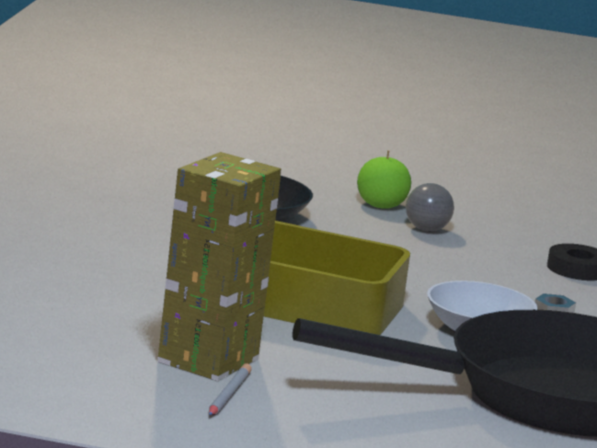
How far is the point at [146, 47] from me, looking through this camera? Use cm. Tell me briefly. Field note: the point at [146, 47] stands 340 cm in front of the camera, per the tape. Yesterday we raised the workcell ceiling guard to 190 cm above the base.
The range from the camera to the point at [146, 47] is 340 cm.
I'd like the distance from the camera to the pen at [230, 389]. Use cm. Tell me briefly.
The distance from the camera to the pen at [230, 389] is 220 cm.
